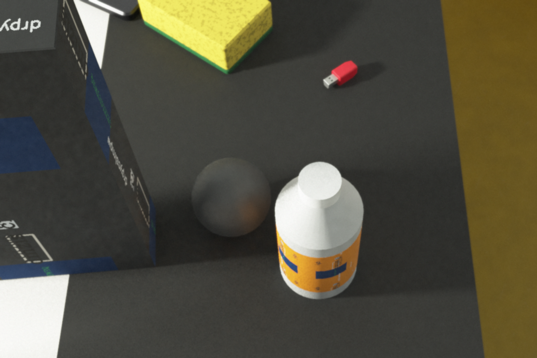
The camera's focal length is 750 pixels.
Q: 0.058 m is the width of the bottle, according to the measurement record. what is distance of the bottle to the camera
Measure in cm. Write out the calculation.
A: Physical size ~ 5.8 cm, as given
Opposite edges: (276, 225), (360, 235)
Size in pixels = sqrt((360 - 276)**2 + (235 - 225)**2) = 85 px
Distance from the camera = focal length * physical size / size in pixels = 750 * 5.8 / 85 = 51.2 cm
